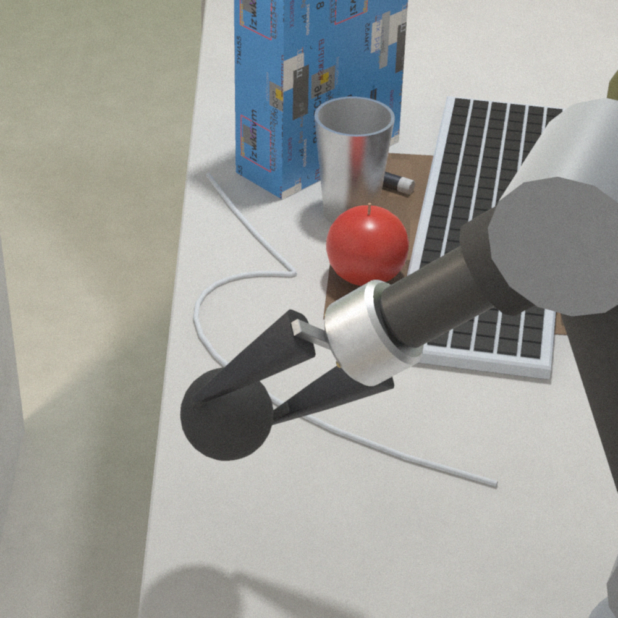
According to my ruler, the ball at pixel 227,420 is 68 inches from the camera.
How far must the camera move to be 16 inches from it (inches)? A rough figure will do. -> 52 inches
